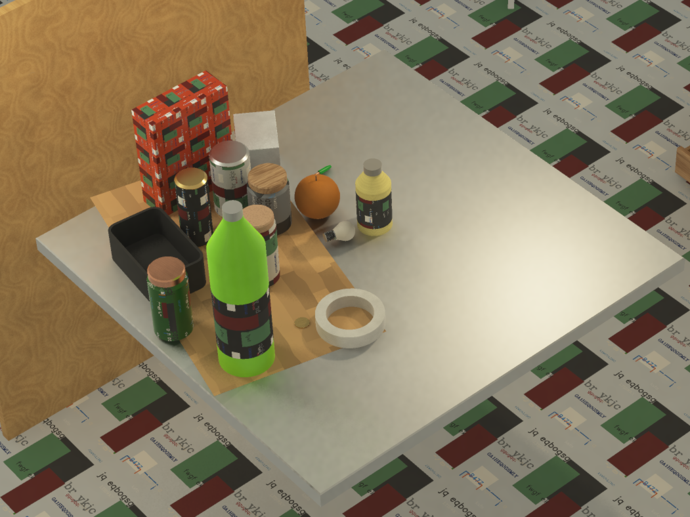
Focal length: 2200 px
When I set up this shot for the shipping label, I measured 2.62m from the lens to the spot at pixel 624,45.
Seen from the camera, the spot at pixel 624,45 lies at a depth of 2.62m.
